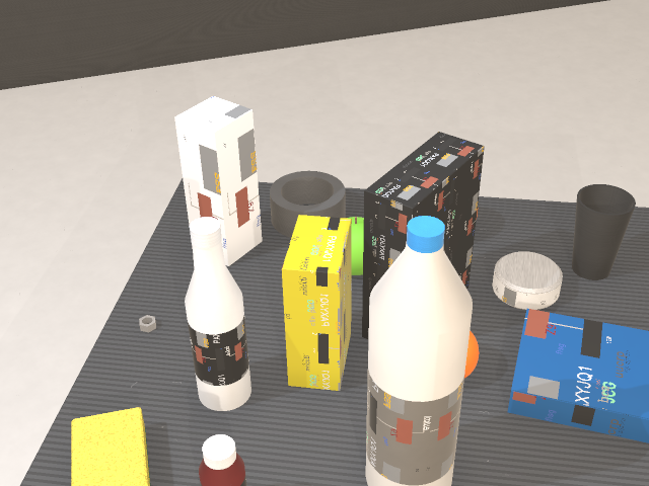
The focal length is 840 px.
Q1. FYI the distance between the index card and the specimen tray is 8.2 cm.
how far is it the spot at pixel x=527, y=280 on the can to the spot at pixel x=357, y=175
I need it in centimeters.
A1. Taking depth into account, the spot at pixel x=527, y=280 on the can and the spot at pixel x=357, y=175 are 199.5cm apart.

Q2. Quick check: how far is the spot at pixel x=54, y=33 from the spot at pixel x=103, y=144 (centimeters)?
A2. From the spot at pixel x=54, y=33 to the spot at pixel x=103, y=144 it is 67.6cm.

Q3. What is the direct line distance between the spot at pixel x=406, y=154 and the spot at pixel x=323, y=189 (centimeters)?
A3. Taking depth into account, the spot at pixel x=406, y=154 and the spot at pixel x=323, y=189 are 194cm apart.

